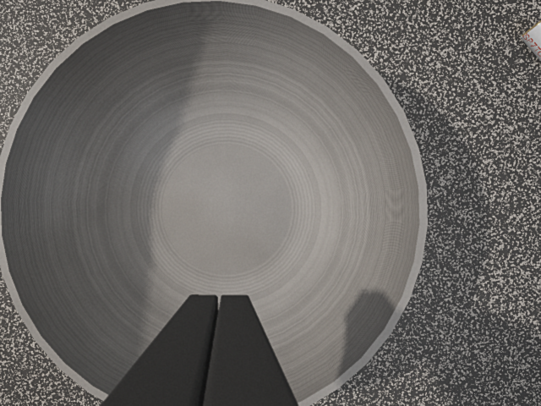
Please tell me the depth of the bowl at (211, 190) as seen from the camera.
Roughly 18.9 centimeters

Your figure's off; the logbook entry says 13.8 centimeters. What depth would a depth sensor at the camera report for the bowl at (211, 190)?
13.8 centimeters

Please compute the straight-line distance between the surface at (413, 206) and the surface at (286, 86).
Roughly 5.8 centimeters

